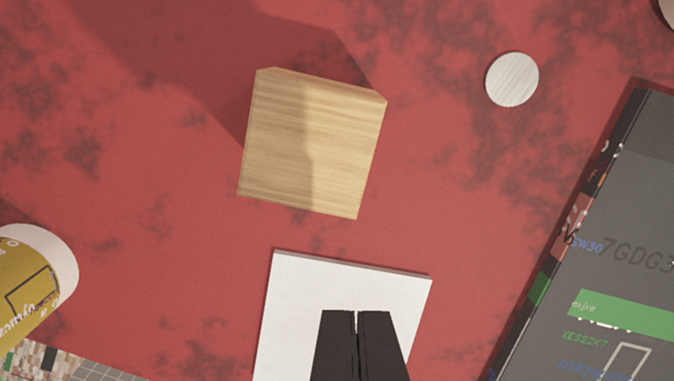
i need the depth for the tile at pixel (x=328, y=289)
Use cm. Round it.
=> 21 cm
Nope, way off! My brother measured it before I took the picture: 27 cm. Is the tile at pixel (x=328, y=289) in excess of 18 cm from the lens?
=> yes
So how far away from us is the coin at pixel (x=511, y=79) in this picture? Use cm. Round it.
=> 23 cm
